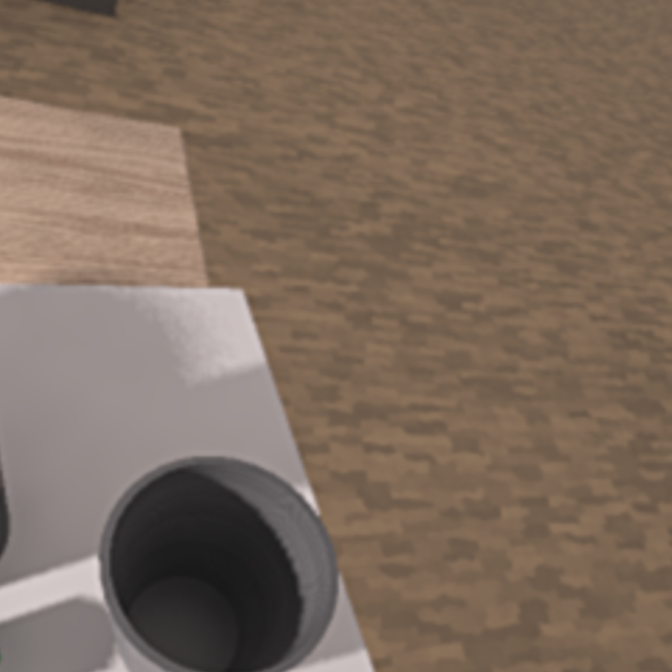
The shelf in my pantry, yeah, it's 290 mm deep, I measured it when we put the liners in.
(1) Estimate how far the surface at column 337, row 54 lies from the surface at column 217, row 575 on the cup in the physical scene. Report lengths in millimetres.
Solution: 2489 mm.
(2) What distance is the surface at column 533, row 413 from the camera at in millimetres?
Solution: 1444 mm.
